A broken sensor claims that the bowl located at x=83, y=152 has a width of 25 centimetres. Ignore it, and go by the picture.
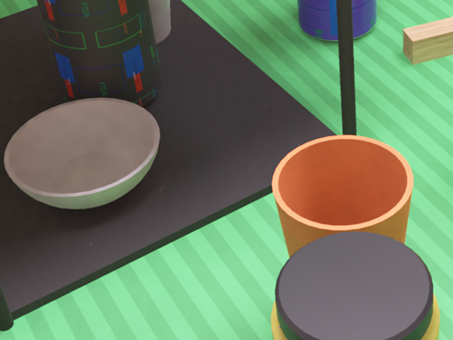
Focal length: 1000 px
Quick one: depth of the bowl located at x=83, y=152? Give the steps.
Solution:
Physical size ≈ 10.0 cm
Endpoints: (5, 167), (158, 141)
Size in pixels = √((158 - 5)² + (167 - 141)²) = 155 px
Distance from the camera = focal length · physical size / size in pixels = 1000 · 10.0 / 155 = 64.5 cm
